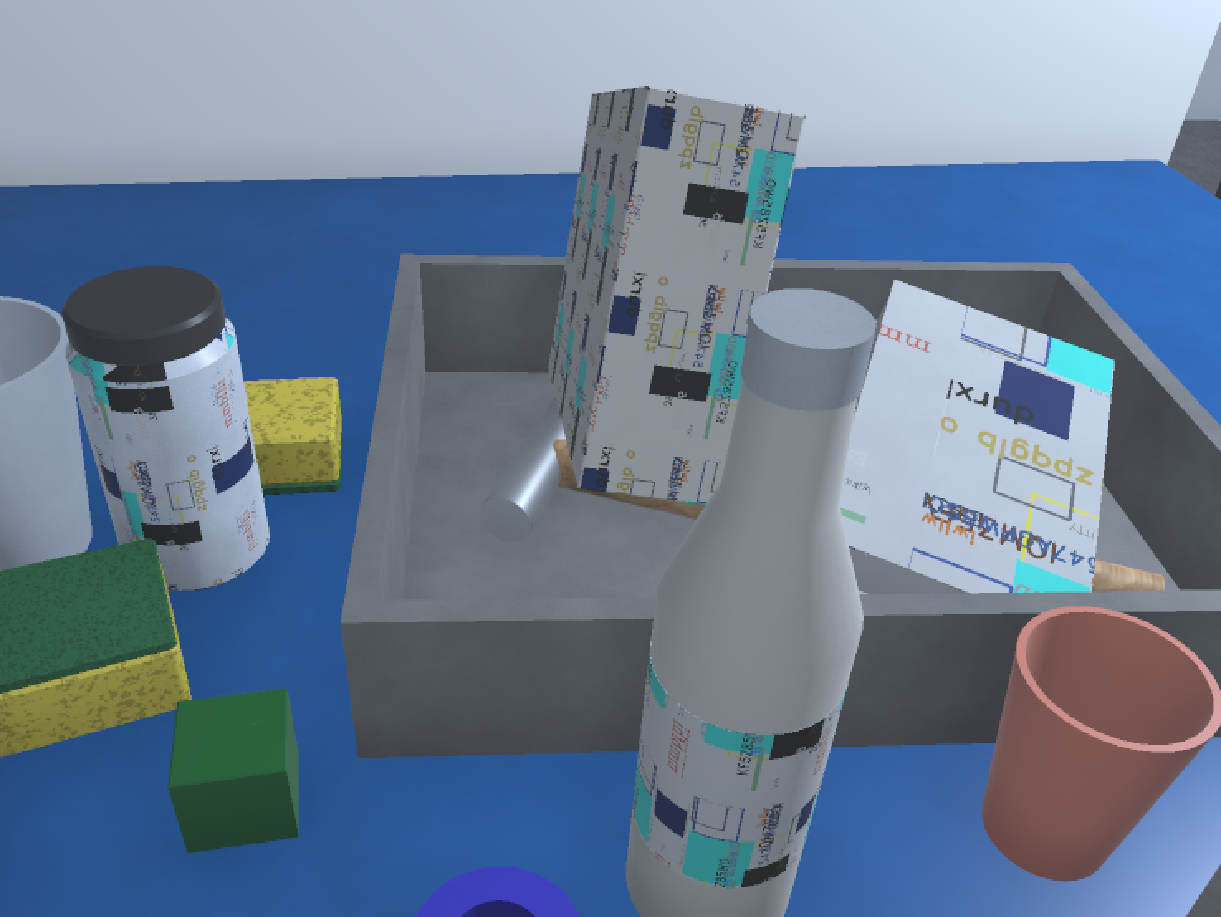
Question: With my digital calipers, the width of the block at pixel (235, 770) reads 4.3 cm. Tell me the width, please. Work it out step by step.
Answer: Physical span = 4.3 cm (given)
No estimate is needed, so the answer is 4.3 cm.
